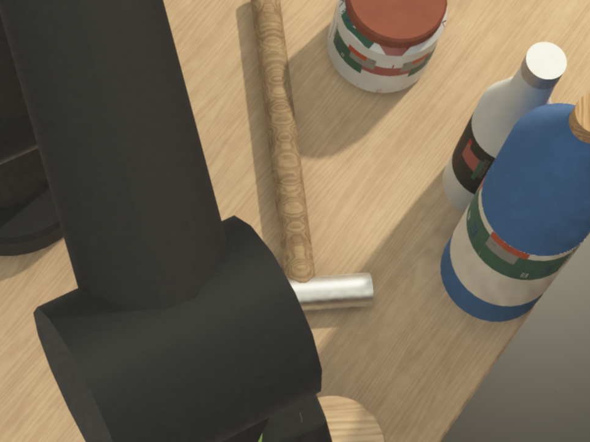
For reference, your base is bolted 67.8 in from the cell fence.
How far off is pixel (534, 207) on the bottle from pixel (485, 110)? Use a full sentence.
Between pixel (534, 207) on the bottle and pixel (485, 110), the distance is 5.5 in.
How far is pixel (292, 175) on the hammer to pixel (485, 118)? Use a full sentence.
The Euclidean distance from pixel (292, 175) on the hammer to pixel (485, 118) measures 7 in.
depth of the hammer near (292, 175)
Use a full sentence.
The z-distance from the camera to the hammer near (292, 175) is 58.5 in.
